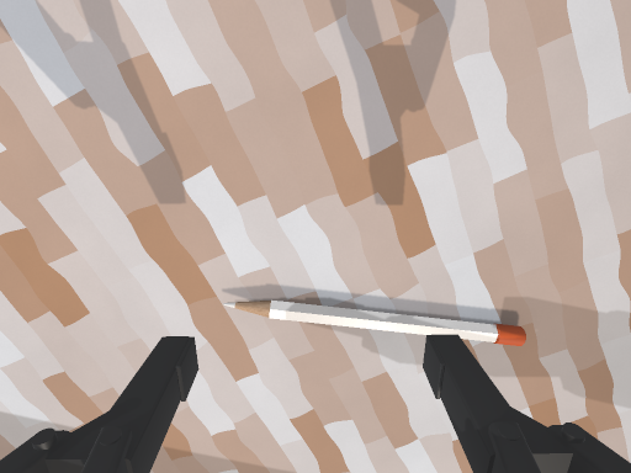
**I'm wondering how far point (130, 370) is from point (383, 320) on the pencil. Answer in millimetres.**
~128 millimetres

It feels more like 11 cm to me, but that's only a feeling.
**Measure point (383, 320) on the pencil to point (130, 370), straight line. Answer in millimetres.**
roughly 128 millimetres

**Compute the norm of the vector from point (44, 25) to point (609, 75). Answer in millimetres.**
It comes to 210 millimetres.

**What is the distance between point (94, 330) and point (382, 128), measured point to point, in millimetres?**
162 millimetres

